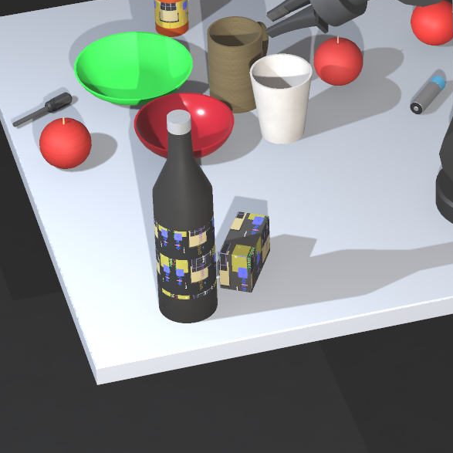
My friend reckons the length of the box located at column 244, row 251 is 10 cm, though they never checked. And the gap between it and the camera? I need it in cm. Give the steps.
True size ~ 10.8 cm
Edges: (228, 289), (260, 214)
Apparent size = sqrt((260 - 228)**2 + (289 - 214)**2) = 82 px
Focal length ~ 3430 px
Depth = focal length * true size / apparent size = 3430 * 10.8 / 82 = 451.8 cm
